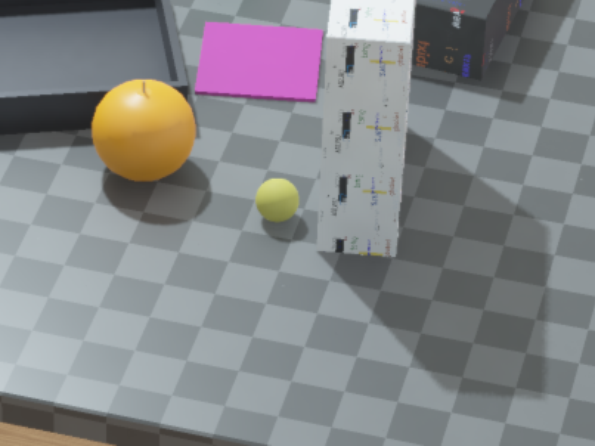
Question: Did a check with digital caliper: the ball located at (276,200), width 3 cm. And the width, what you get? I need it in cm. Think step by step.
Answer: Actual span: about 3.0 cm (as stated)
Answer: 3.0 cm
